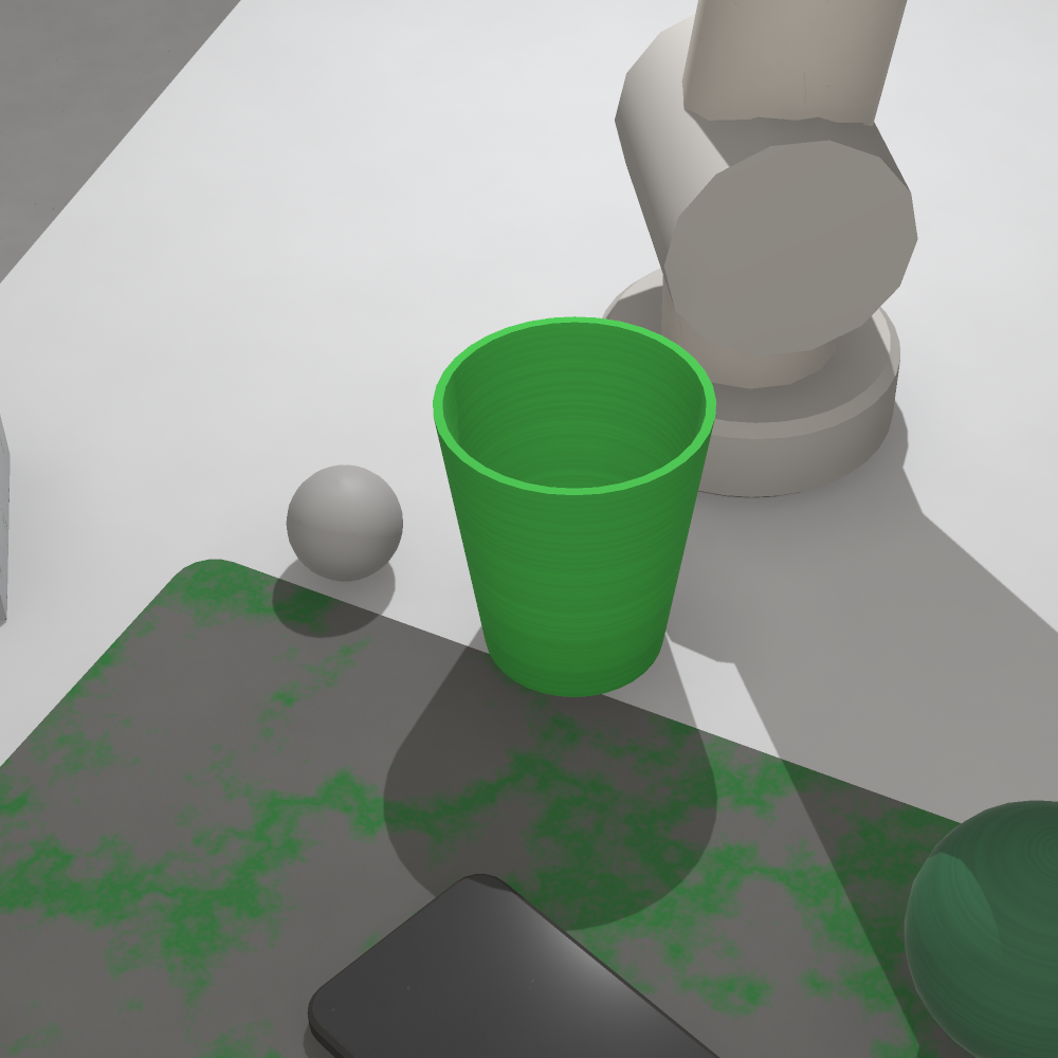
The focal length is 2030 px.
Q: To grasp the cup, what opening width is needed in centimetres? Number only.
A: 7.7
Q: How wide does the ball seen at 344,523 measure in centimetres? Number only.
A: 3.9
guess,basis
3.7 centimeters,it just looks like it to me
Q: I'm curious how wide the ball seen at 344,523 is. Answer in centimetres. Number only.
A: 3.9
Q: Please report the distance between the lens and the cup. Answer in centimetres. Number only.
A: 60.4
